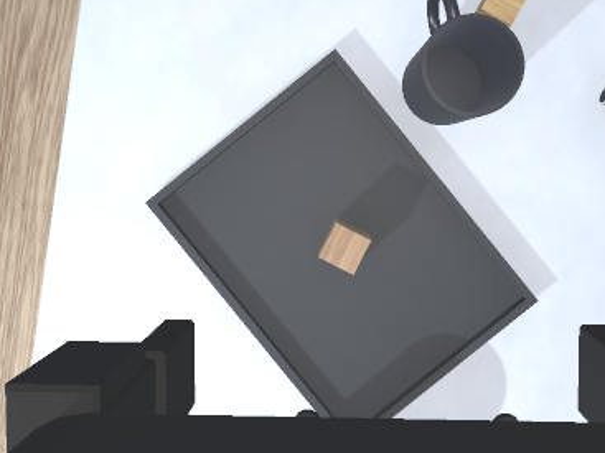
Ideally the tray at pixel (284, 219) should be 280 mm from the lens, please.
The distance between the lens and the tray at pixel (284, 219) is 464 mm.
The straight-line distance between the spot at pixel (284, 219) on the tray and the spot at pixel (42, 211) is 914 mm.
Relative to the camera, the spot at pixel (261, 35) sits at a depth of 446 mm.
